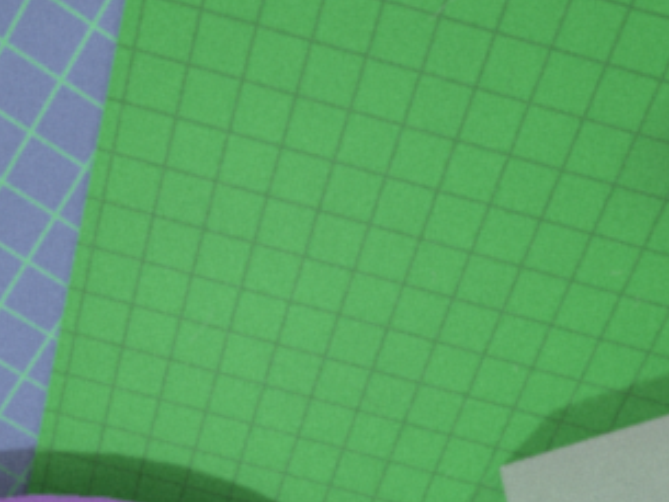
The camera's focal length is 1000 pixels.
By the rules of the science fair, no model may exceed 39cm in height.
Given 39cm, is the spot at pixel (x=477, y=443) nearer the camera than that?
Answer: Yes.
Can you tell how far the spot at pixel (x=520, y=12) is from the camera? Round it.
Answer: Roughly 28cm.
